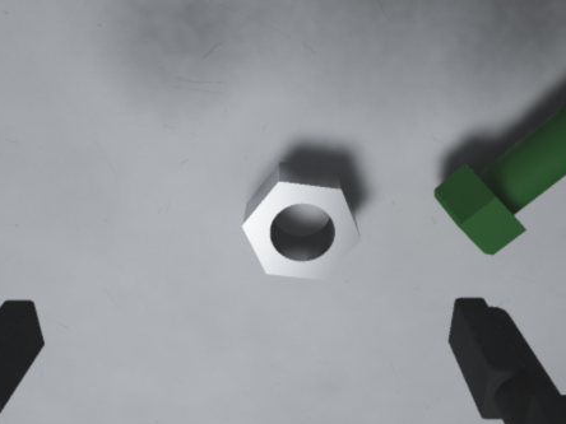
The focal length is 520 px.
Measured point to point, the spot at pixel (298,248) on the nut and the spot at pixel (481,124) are 84 millimetres apart.
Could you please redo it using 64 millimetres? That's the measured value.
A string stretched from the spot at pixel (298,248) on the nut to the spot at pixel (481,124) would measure 64 millimetres.
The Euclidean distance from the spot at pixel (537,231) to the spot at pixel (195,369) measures 126 millimetres.
